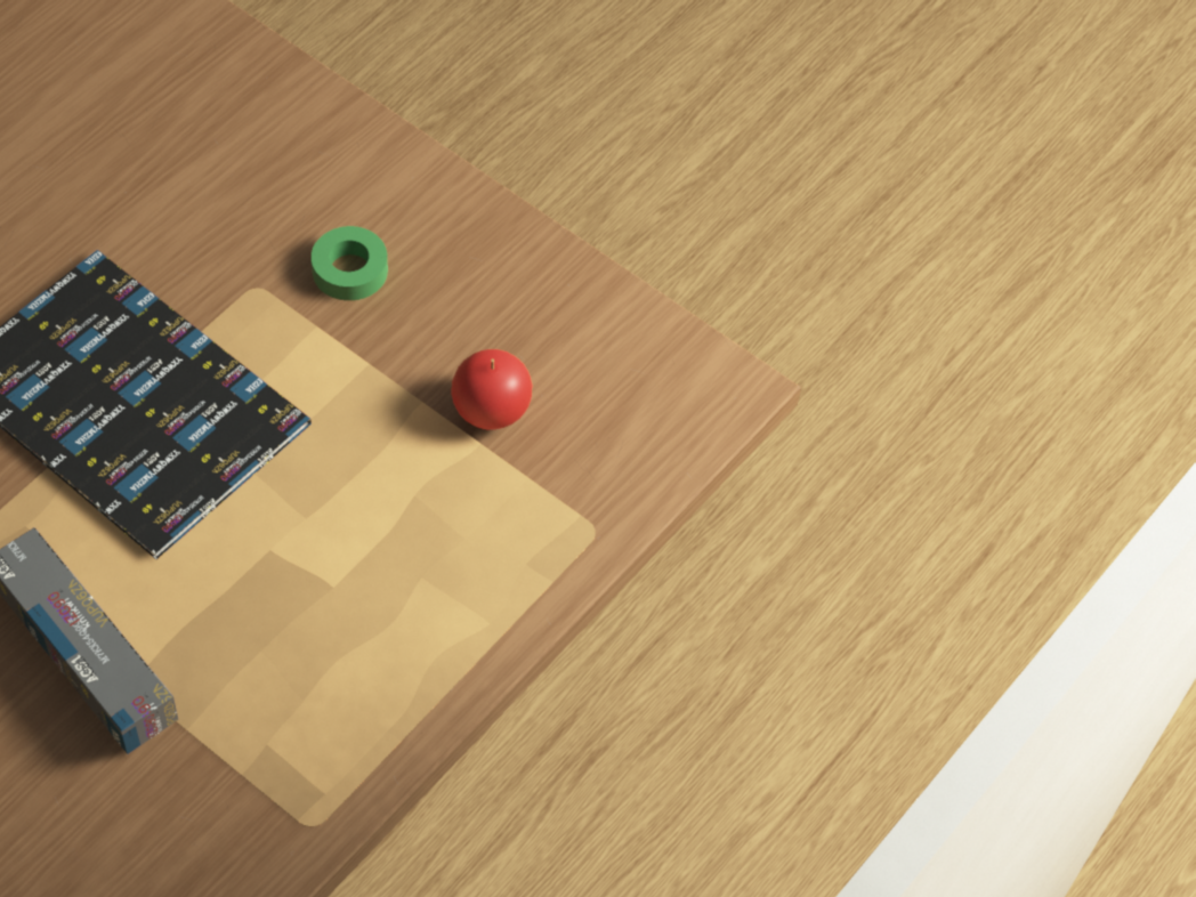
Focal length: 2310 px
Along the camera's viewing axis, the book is 1.78 m out.
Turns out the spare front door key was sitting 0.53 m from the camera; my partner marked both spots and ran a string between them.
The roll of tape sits 1.86 m from the camera.
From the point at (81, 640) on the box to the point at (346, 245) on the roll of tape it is 0.41 m.
